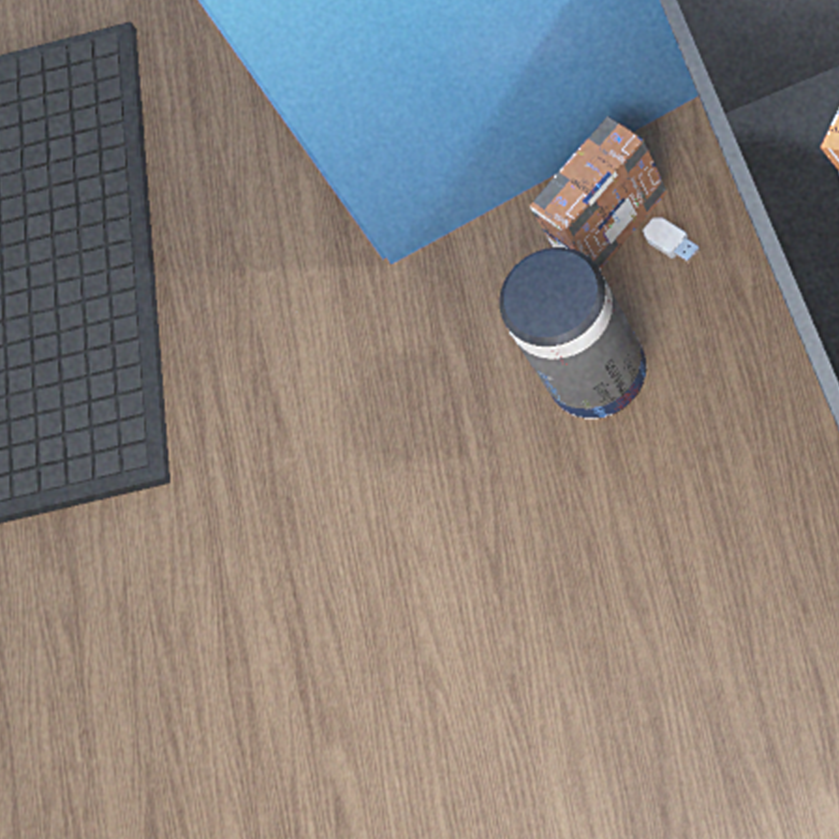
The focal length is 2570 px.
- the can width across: 6 centimetres
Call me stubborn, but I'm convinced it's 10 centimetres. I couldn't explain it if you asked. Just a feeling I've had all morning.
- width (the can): 6 centimetres
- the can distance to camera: 153 centimetres
